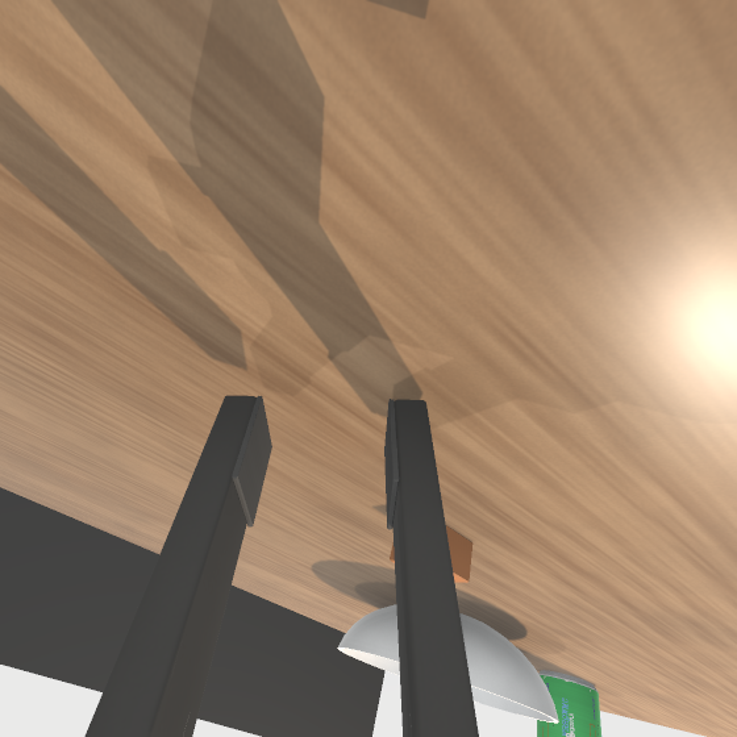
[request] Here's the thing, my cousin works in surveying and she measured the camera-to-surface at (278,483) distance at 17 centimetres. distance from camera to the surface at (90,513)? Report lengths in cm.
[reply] 38
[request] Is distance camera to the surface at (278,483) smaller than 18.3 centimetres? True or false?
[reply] true
